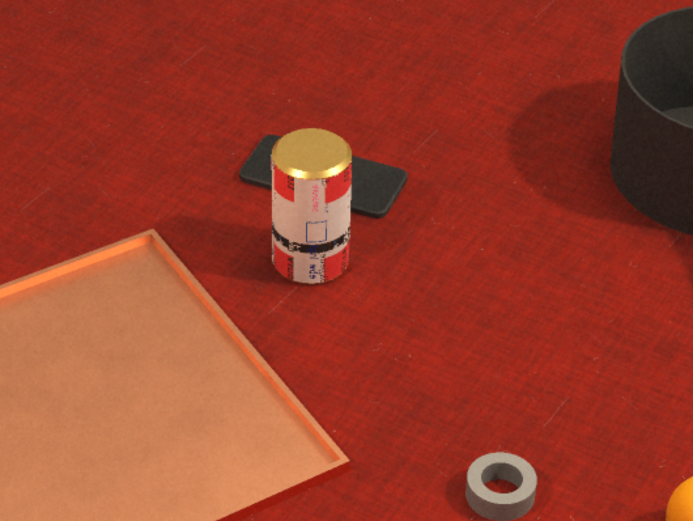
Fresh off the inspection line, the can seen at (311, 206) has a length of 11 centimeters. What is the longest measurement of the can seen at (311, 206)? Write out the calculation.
Physical size = 11.0 cm (given)
There's nothing to calculate: the length is 11.0 cm.
